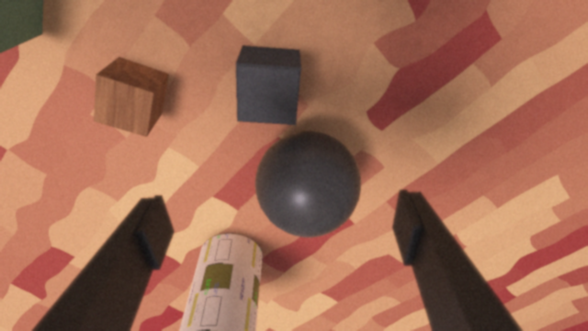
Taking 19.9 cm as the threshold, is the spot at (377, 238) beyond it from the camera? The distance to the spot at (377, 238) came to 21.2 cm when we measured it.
Yes
